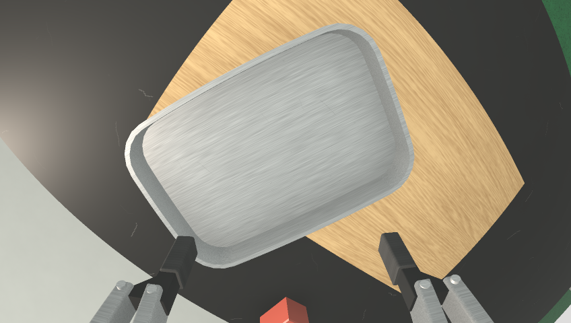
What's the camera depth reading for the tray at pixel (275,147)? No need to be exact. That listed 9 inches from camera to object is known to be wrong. Around 10 inches
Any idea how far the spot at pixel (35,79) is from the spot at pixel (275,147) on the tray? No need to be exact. Around 11 inches
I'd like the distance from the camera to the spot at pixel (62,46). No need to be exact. Around 8 inches
